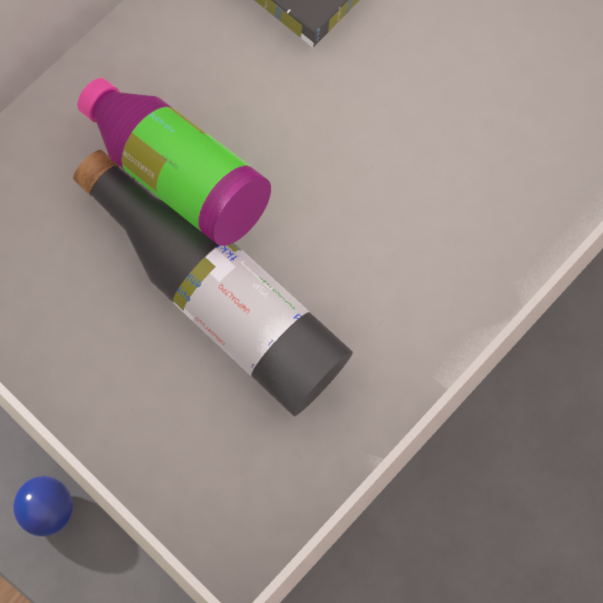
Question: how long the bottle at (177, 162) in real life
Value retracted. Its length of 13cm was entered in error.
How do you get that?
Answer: Distance from the camera ≈ 102.5 cm
Endpoints: (83, 89), (255, 221)
Apparent size = sqrt((255 - 83)^2 + (221 - 89)^2) = 217 px
Focal length ≈ 1460 px
True size = distance from the camera * apparent size / focal length = 102.5 * 217 / 1460 = 15.2 cm
